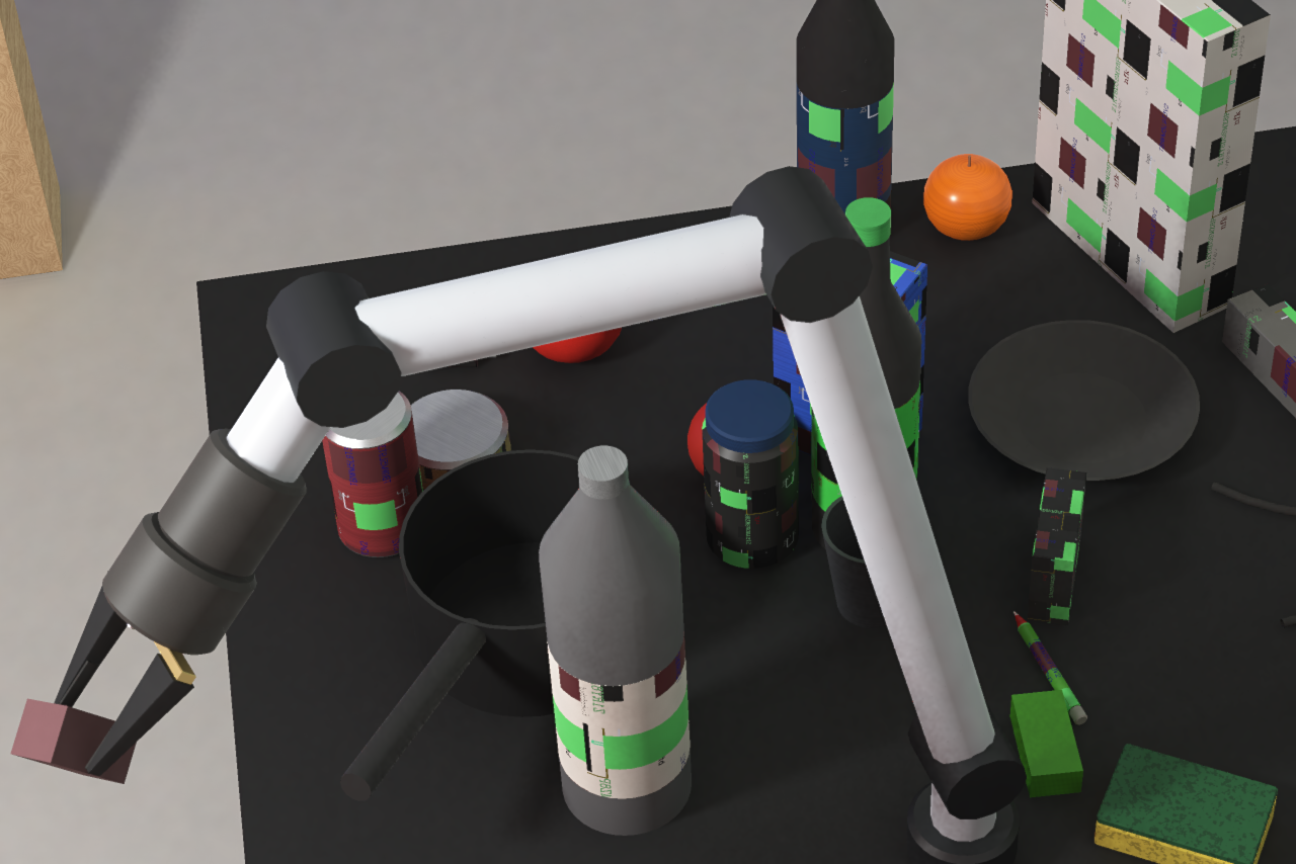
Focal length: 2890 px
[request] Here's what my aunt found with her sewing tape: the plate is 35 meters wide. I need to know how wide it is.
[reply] About 0.17 meters, going by the photo. Is 35 meters a typo?
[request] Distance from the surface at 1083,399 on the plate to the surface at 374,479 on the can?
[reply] 0.55 meters
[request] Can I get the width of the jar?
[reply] 0.07 meters
